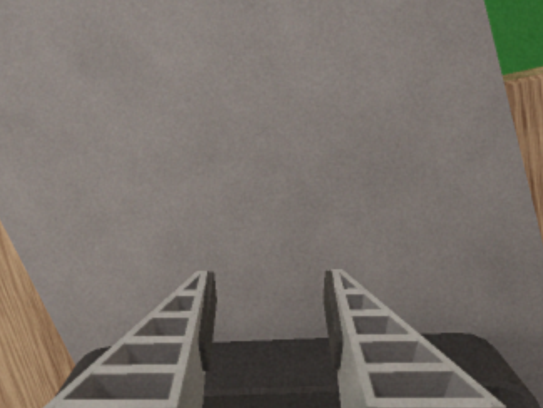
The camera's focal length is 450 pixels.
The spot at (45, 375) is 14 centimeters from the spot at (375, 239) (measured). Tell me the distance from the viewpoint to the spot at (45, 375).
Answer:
roughly 18.1 centimeters
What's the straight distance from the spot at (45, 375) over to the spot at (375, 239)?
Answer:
14 centimeters
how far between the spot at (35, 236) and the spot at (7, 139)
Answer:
roughly 3.6 centimeters
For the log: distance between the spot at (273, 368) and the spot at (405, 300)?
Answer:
roughly 5.5 centimeters
